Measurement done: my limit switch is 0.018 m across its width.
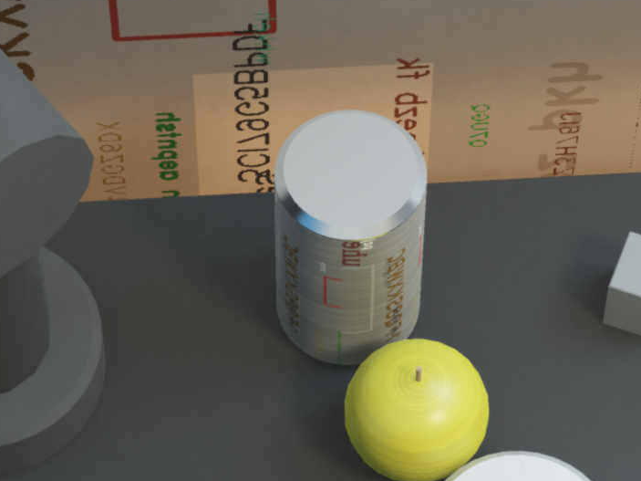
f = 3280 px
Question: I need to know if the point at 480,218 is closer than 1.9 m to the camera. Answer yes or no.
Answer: Yes

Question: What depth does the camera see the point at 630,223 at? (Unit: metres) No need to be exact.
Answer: 1.5 m

